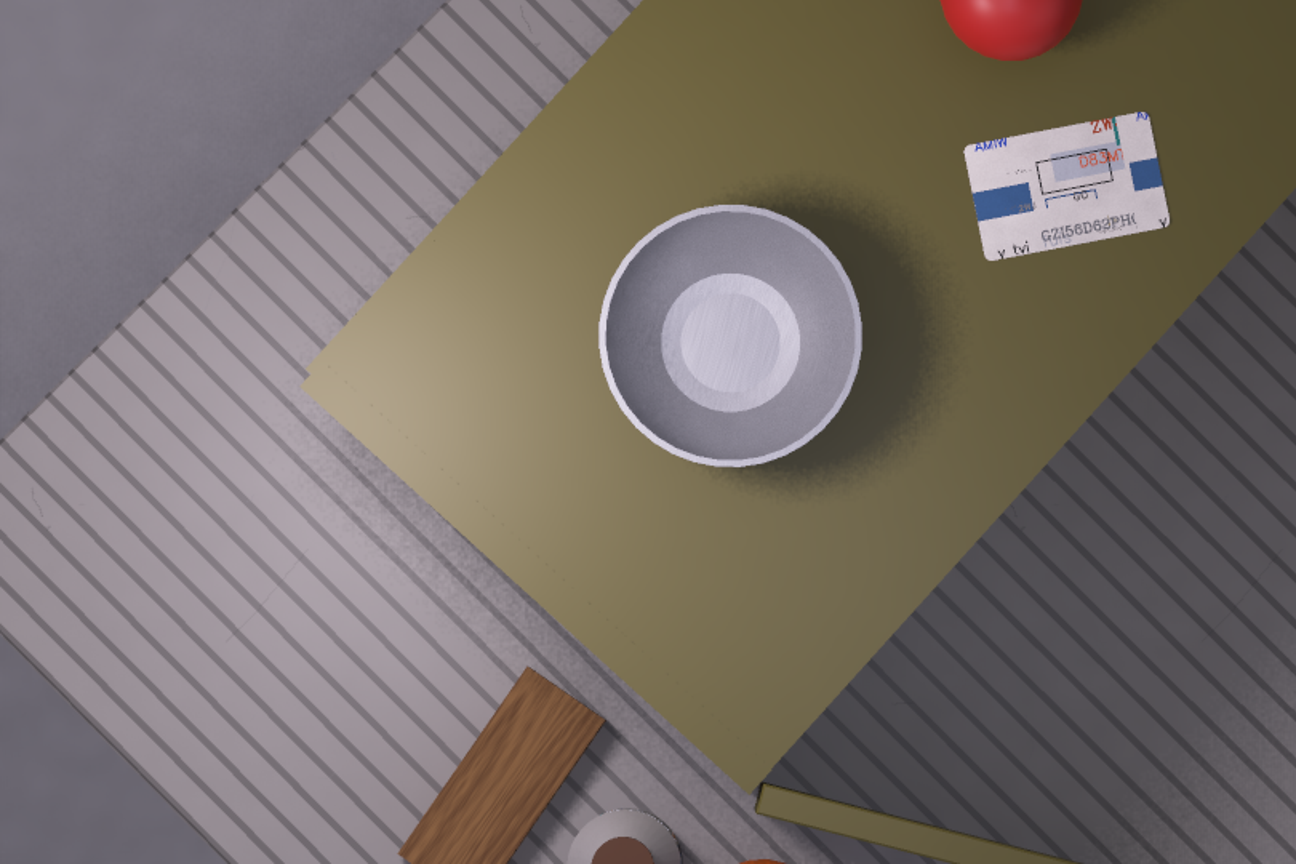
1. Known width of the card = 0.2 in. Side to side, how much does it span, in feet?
That 0.2 in doesn't fit this picture. I'd estimate 0.2 feet.
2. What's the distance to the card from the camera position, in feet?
Approximately 8.1 feet.
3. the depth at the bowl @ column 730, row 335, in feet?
Depth: 8.1 feet.
